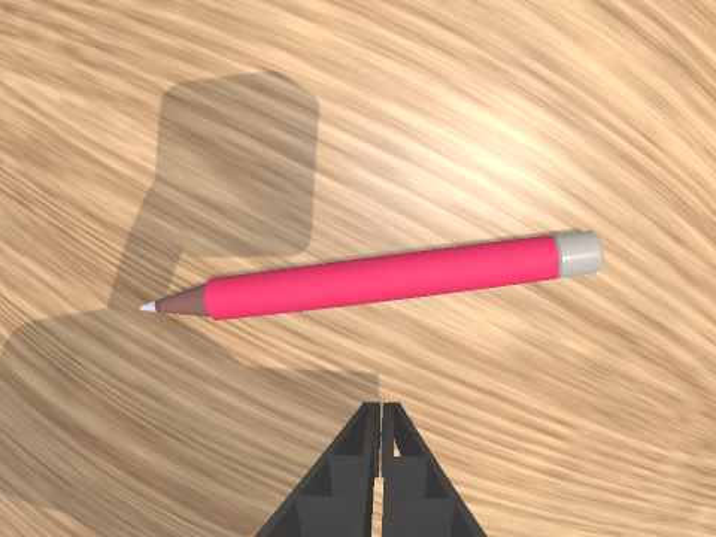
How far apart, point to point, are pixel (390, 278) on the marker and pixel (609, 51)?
95 millimetres
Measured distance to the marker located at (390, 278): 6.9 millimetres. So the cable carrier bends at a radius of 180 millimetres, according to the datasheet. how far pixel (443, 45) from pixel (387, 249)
60 millimetres
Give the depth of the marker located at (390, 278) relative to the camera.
Roughly 108 millimetres. The 6.9 millimetres figure must have the wrong number or unit.
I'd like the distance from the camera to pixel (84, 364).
140 millimetres
